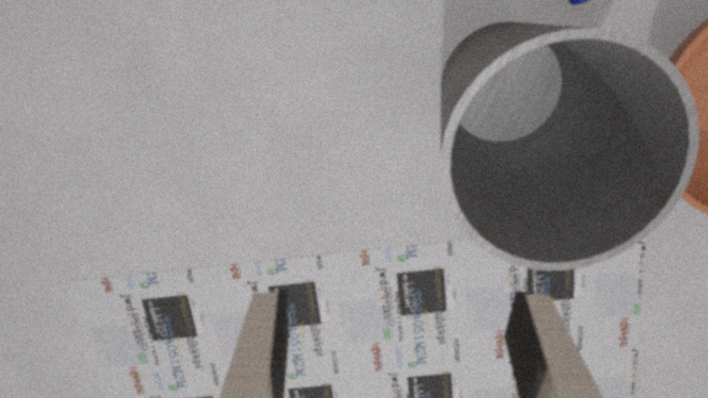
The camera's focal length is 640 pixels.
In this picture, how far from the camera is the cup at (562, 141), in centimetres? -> Approx. 27.6cm.
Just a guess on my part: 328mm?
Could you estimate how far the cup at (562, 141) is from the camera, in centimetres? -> Approx. 27.6cm.
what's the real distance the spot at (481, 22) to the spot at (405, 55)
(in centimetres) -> Approx. 3.6cm.
